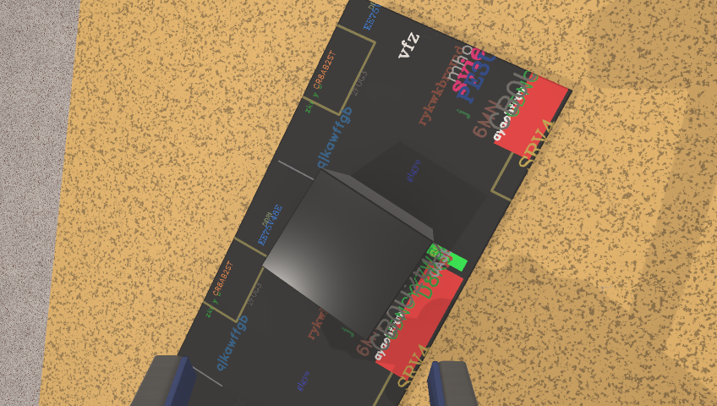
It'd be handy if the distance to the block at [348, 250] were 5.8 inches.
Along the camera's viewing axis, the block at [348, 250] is 4.5 inches out.
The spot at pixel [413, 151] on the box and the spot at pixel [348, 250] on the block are 2.3 inches apart.
